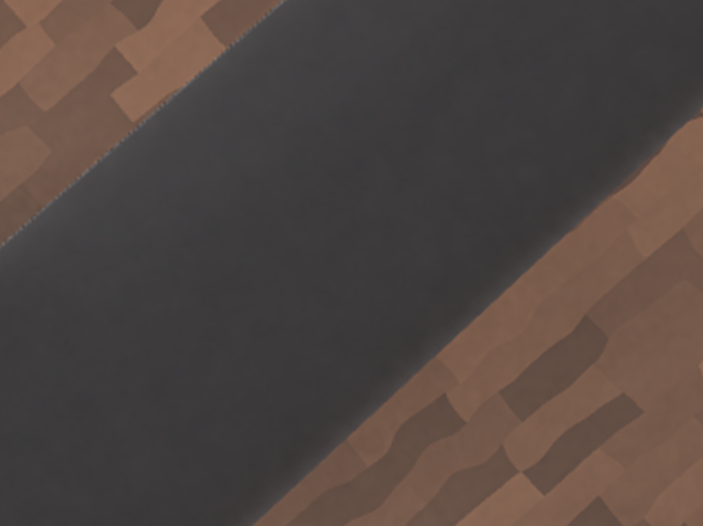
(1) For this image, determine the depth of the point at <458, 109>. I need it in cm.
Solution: The point at <458, 109> has a depth from the camera of 84.9 centimetres.
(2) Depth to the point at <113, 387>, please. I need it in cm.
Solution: The point at <113, 387> sits 81.6 centimetres from the camera.
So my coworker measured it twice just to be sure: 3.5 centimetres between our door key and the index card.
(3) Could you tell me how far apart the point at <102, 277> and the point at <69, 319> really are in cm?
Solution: Straight-line distance, the point at <102, 277> to the point at <69, 319>: 1.2 centimetres.
